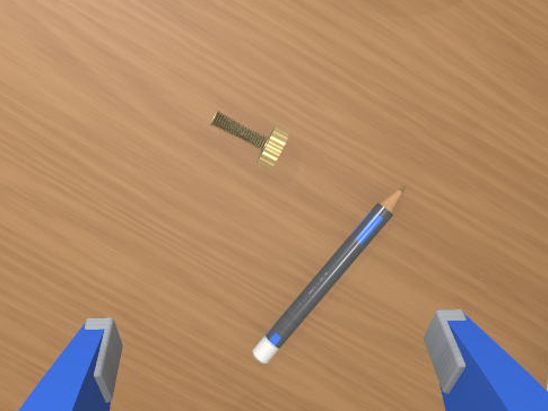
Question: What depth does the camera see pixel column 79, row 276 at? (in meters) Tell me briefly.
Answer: Estimated at 0.218 m.

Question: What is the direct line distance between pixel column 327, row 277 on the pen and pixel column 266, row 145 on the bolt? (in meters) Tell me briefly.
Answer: Straight line: 0.07 m.

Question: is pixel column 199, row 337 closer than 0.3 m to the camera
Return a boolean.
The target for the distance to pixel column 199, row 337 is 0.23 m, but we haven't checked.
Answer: True

